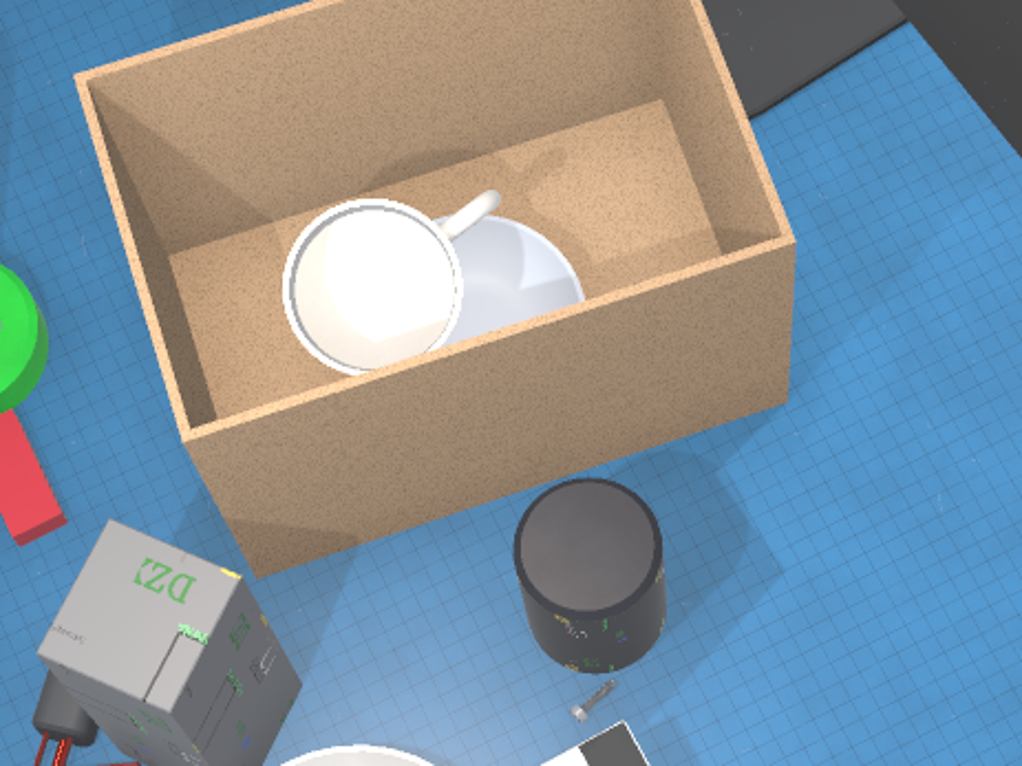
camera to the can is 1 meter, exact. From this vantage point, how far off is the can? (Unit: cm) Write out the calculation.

Depth = 100.0 cm (your figure)
No estimate is needed, so the answer is 100.0 cm.
